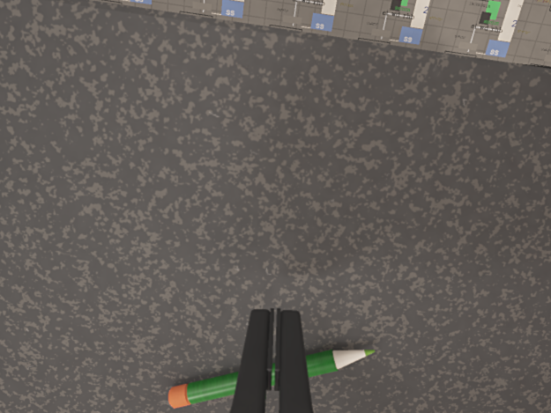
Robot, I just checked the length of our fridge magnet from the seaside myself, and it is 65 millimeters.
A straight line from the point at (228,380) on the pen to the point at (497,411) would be 120 millimeters long.
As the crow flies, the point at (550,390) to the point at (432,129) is 132 millimeters.
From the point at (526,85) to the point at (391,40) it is 825 millimeters.
